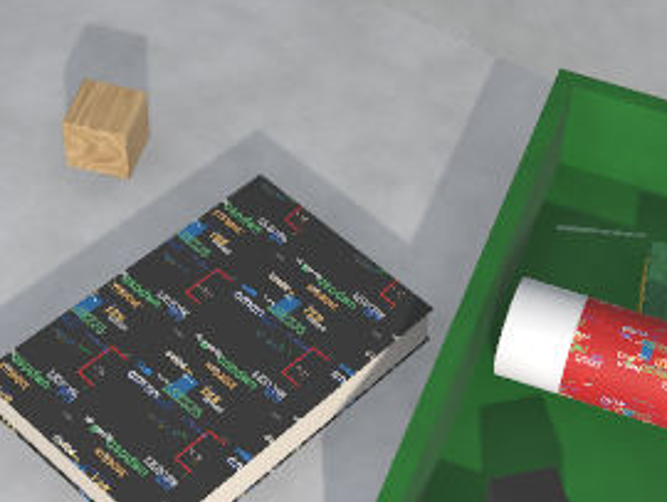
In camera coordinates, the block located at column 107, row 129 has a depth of 106.7 cm.
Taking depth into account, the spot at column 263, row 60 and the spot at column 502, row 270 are 27.3 cm apart.
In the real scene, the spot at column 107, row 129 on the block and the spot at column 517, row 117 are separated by 27.5 cm, point to point.
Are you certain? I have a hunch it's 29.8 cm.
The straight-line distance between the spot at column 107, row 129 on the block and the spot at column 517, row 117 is 27.5 cm.
